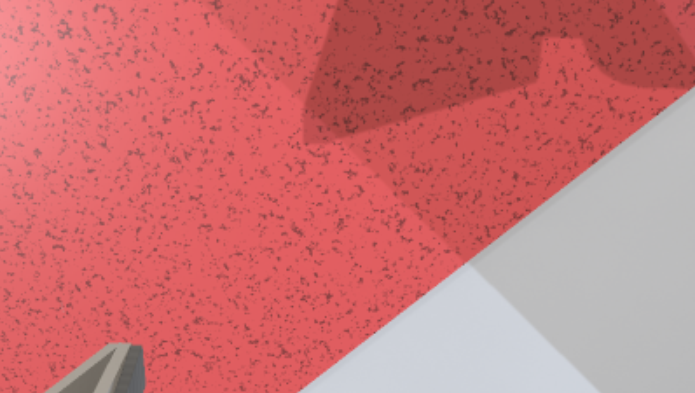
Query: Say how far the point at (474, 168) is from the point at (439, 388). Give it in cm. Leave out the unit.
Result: 5.7
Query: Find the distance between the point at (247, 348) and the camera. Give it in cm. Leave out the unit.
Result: 18.7
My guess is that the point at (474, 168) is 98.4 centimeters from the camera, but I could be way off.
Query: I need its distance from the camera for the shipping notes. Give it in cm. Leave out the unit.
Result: 16.9
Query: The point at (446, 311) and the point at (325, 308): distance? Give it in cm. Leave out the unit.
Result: 2.7
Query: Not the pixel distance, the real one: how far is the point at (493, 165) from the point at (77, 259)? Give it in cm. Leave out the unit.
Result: 8.7
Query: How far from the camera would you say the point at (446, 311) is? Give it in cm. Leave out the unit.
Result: 18.7
